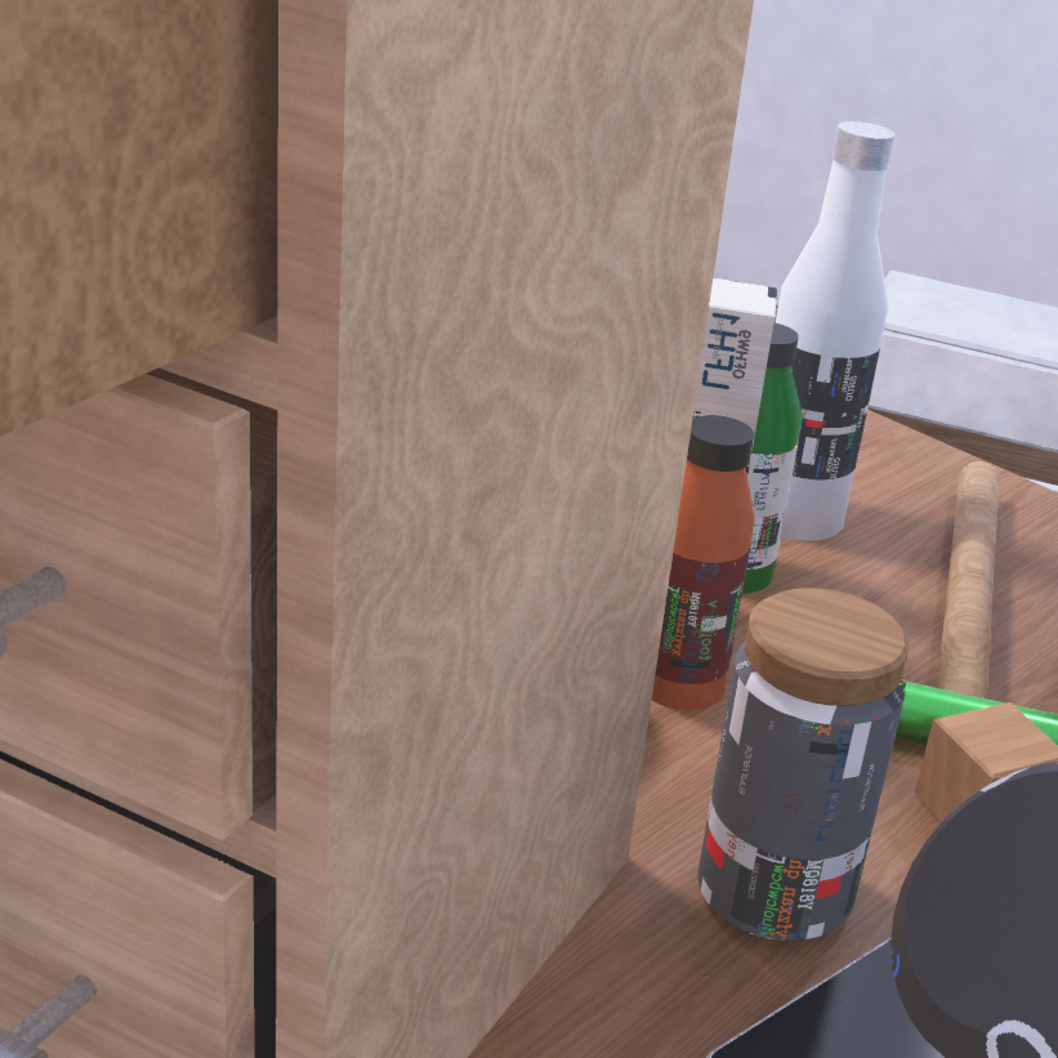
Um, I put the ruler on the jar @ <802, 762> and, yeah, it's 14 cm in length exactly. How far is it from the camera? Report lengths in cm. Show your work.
True span = 14.0 cm (your figure)
Edges: (772, 939), (836, 590)
Span in pixels = sqrt((836 - 772)^2 + (939 - 590)^2) = 355 px
Focal length ≈ 1570 px
Distance = focal length * true span / span in pixels = 1570 * 14.0 / 355 = 61.9 cm
